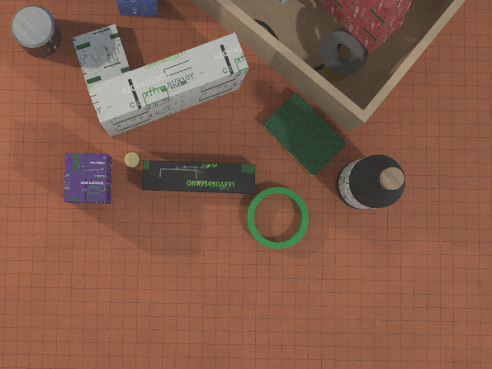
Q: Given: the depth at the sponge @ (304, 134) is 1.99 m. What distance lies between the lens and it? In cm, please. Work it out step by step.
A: Distance = 199.0 cm (given)
No estimate is needed, so the answer is 199.0 cm.
